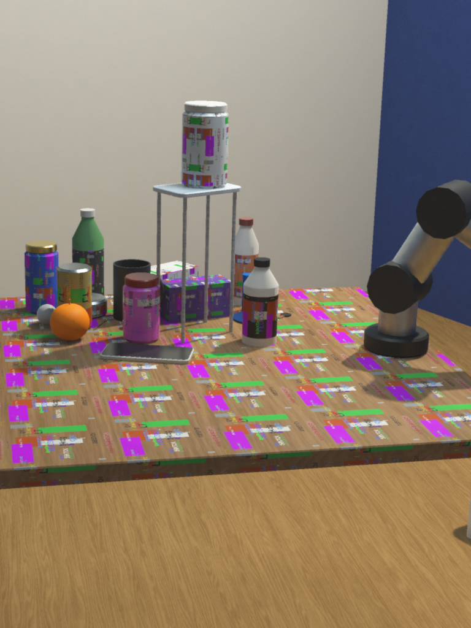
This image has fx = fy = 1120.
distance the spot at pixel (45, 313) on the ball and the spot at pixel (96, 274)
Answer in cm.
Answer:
18 cm
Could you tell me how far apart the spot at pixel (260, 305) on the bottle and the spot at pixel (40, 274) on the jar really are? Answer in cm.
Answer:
46 cm
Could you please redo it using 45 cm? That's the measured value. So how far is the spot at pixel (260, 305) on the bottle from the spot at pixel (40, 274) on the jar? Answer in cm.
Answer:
45 cm
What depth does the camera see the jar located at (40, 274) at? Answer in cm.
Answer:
216 cm
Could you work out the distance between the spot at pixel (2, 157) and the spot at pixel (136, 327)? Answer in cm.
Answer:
268 cm
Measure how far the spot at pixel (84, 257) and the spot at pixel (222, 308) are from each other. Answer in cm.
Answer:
29 cm
